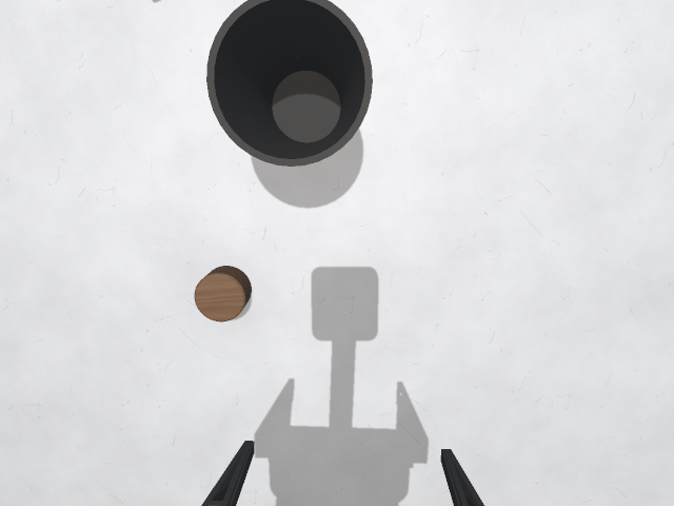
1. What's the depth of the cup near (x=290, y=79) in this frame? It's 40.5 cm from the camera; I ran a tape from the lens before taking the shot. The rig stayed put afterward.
The camera is 40.5 cm from the cup near (x=290, y=79).
